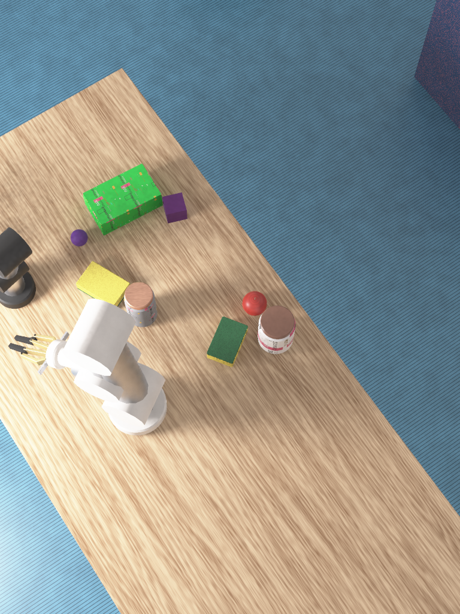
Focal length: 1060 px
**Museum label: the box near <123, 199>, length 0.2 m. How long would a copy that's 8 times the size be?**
1.6 m

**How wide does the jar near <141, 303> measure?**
0.08 m

